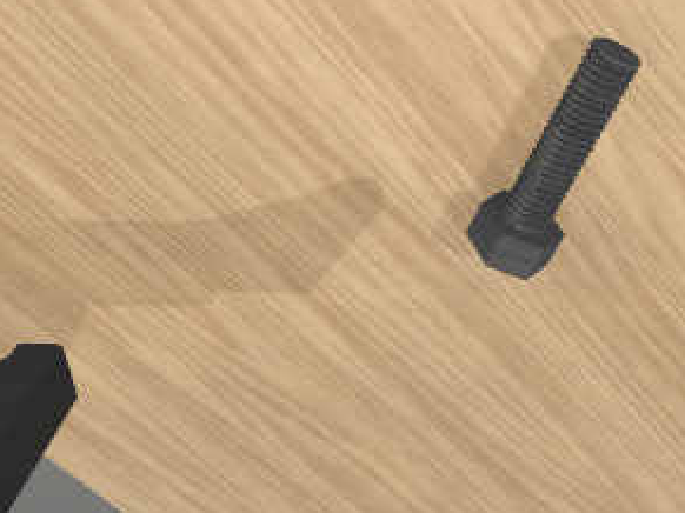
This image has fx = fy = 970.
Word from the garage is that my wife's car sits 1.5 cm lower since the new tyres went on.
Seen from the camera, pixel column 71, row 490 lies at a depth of 183.3 cm.
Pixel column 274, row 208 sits 24.5 cm from the camera.
